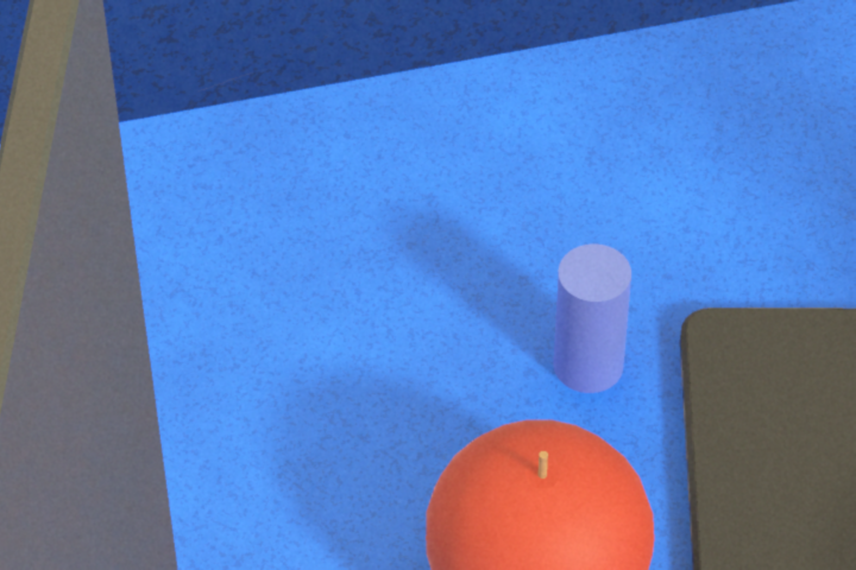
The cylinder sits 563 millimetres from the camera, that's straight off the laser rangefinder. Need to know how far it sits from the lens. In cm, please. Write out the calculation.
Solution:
Distance = 56.3 cm (given)
Answer: 56.3 cm
